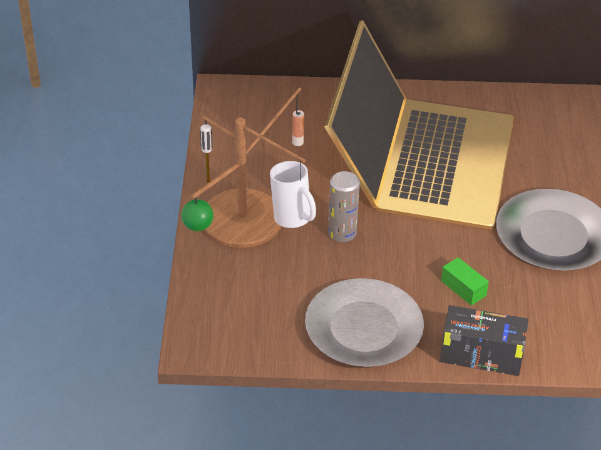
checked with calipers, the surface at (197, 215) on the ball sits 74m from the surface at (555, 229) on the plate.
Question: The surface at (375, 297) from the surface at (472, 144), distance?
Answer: 0.46m.

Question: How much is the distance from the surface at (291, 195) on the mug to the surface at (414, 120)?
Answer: 0.47m.

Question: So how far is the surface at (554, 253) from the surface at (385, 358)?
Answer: 0.41m.

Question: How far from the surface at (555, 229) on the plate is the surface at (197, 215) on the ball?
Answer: About 0.67m, going by the photo. Is 74m a typo?

